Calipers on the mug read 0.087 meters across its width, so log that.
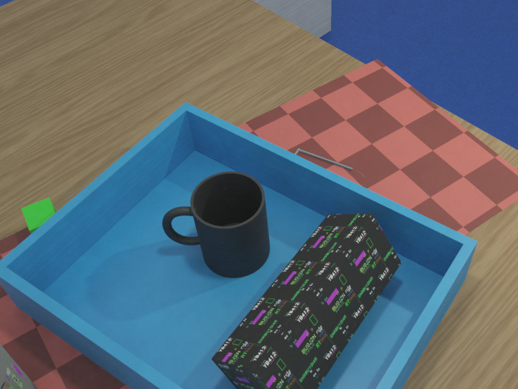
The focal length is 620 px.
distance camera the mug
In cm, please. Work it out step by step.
Actual span = 8.7 cm (given)
Endpoints: (194, 190), (265, 261)
Span in the image = √((265 − 194)² + (261 − 190)²) = 100 px
Depth = focal length × actual span ÷ span in the image = 620 × 8.7 ÷ 100 = 53.9 cm
